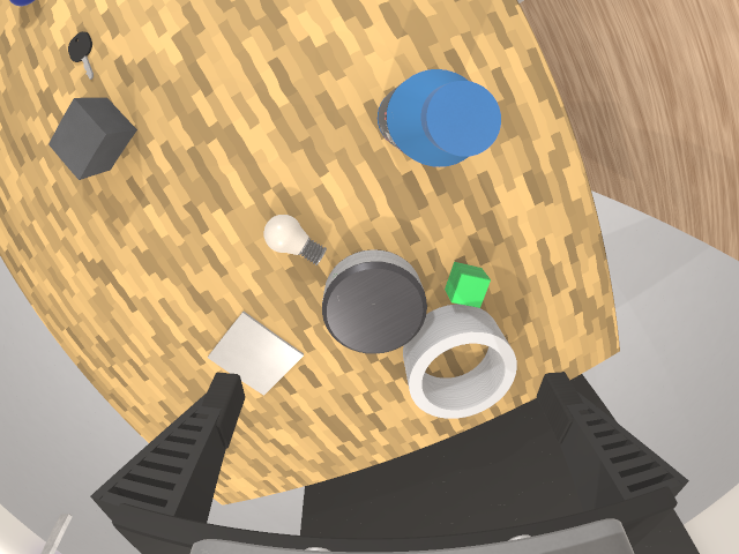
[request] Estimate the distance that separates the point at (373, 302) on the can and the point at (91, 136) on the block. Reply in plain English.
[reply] It comes to 25.9 cm.
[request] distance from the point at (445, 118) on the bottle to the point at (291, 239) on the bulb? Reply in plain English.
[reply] Close to 17.3 cm.
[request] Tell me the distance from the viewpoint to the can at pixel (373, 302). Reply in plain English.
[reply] The depth is 29.2 cm.
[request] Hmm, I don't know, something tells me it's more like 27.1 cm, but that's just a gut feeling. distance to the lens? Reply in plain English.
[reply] Somewhere near 29.2 cm.
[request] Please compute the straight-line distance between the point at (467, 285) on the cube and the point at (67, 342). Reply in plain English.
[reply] That's roughly 44.9 cm.
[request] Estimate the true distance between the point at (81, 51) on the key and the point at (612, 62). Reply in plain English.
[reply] The distance is about 69.7 cm.
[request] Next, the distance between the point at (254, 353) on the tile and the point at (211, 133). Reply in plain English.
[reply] Estimated: 20.6 cm.
